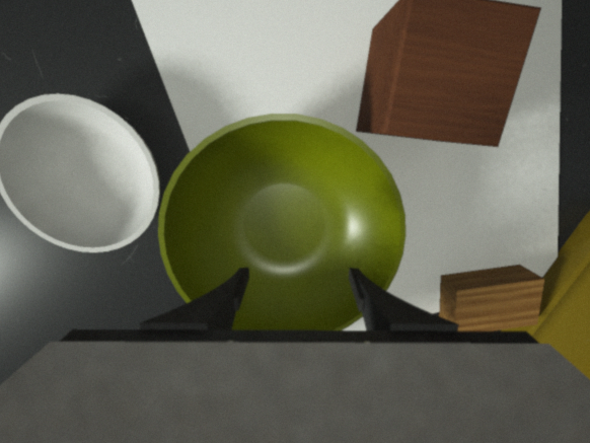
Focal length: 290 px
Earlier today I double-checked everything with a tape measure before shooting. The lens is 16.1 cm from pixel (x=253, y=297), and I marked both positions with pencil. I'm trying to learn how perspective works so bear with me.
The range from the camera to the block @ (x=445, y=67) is 10.1 cm.
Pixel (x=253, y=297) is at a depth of 16.1 cm.
